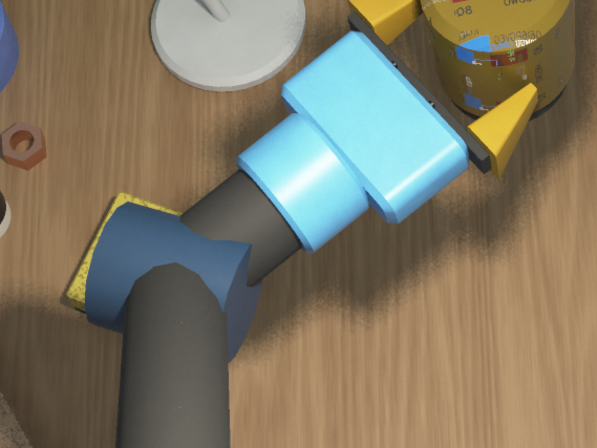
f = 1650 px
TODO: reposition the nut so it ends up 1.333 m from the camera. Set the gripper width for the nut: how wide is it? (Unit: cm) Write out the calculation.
Depth ~ 132.6 cm
Endpoints: (5, 159), (42, 132)
Size in the image = sqrt((42 - 5)**2 + (159 - 132)**2) = 46 px
Actual size = depth * size in the image / focal length = 132.6 * 46 / 1650 = 3.7 cm
